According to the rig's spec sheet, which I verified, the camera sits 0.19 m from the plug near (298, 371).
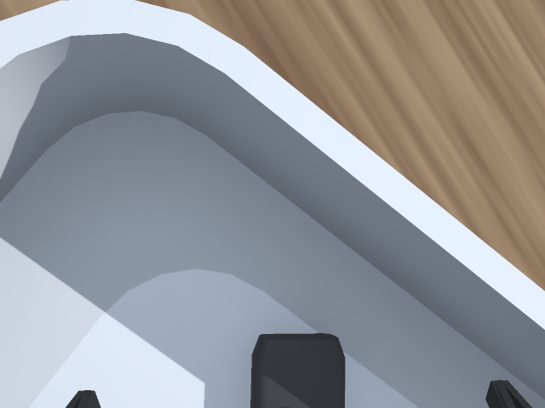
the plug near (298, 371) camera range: 0.19 m.
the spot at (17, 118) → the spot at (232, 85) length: 0.07 m.
